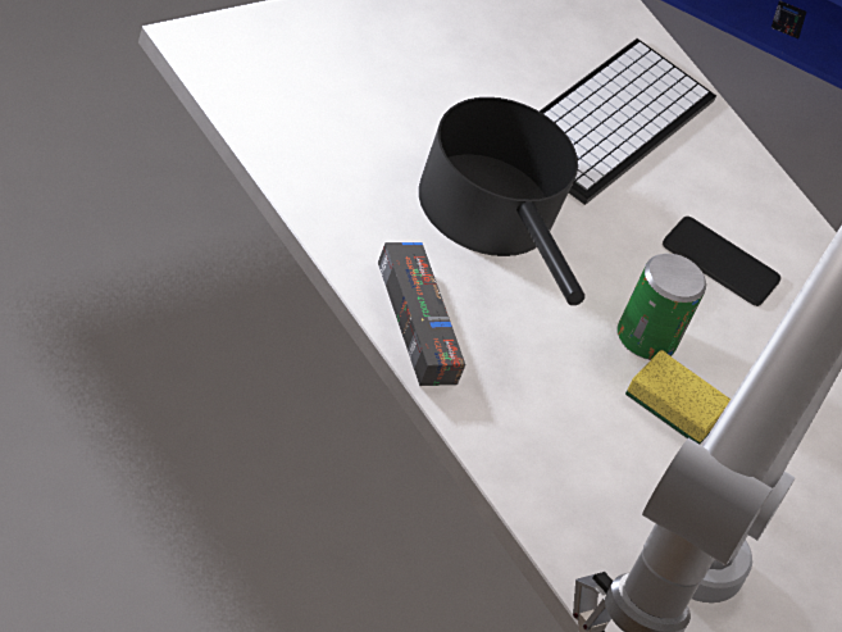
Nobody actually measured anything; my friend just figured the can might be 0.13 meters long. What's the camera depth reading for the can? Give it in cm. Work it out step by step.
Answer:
Physical span ≈ 12.6 cm
Edge pixels: (636, 355), (685, 258)
Apparent span = √((685 - 636)² + (355 - 258)²) = 109 px
Focal length ≈ 2770 px
Depth = focal length · physical span / apparent span = 2770 · 12.6 / 109 = 320.2 cm
